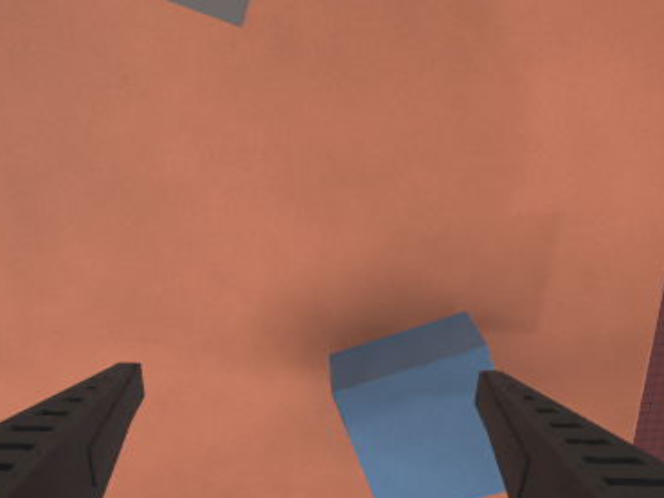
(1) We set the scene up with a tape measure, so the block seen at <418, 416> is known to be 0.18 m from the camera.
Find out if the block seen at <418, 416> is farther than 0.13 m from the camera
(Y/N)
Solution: Y
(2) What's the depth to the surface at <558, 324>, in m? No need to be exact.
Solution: roughly 0.2 m
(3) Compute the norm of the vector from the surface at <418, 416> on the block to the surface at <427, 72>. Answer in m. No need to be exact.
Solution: roughly 0.11 m
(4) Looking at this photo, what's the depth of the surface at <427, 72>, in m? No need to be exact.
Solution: roughly 0.18 m
